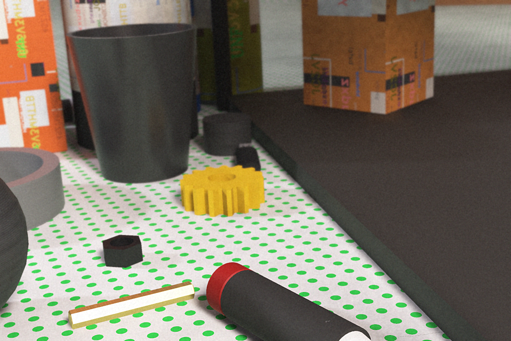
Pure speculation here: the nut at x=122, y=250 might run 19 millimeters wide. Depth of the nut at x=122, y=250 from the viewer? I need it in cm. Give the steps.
True size ≈ 1.6 cm
Opposite edges: (103, 253), (142, 248)
Apparent size = √((142 - 103)² + (253 - 248)²) = 39 px
Focal length ≈ 740 px
Distance from the camera = focal length × true size / apparent size = 740 × 1.6 / 39 = 30.4 cm
